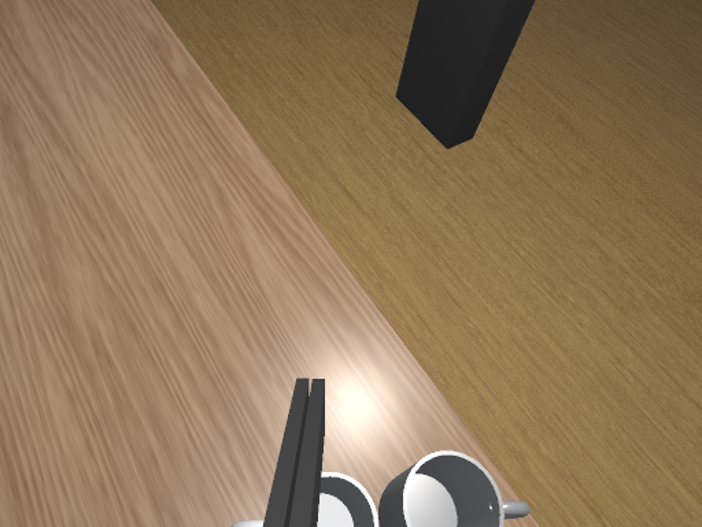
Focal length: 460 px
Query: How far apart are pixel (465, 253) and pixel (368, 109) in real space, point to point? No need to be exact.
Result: Approx. 65 cm.
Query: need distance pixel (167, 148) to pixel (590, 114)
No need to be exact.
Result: Approx. 170 cm.
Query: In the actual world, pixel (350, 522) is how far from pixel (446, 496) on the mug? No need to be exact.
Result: Approx. 9 cm.
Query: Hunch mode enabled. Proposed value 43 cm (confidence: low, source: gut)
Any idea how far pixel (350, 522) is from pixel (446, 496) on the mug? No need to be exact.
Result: Approx. 9 cm.
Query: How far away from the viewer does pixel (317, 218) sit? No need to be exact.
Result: Approx. 135 cm.
